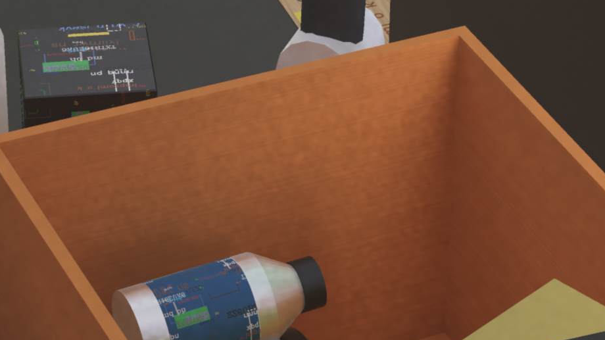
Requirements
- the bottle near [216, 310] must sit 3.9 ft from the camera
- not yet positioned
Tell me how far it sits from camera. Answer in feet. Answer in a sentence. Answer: That's 5.4 ft.
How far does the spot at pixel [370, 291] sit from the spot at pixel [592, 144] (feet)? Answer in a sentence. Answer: That's roughly 2.5 ft.
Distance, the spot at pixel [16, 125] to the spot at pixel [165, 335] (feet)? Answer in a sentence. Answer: The distance is about 1.5 ft.
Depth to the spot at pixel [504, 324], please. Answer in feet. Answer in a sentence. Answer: The spot at pixel [504, 324] sits about 5.2 ft away.
